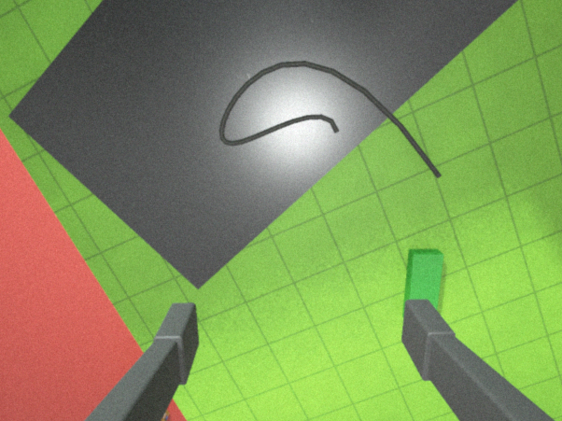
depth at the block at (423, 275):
35.8 cm
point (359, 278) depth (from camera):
37.7 cm
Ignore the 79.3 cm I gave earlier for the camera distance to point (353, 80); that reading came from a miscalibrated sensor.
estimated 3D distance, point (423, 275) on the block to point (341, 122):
17.1 cm
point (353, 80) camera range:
32.4 cm
